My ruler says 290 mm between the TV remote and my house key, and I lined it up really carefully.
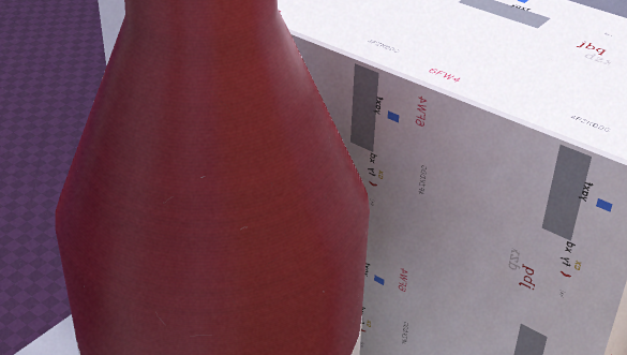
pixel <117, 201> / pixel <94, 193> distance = 8 mm.
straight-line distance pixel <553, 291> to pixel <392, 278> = 51 mm.
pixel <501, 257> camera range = 240 mm.
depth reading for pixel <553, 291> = 235 mm.
